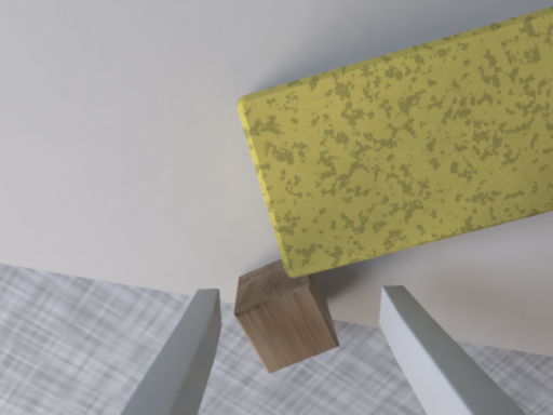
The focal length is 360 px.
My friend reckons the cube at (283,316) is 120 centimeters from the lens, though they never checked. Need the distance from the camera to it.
14.6 centimeters
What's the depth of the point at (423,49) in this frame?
11.3 centimeters
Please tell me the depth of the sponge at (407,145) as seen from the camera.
12.2 centimeters
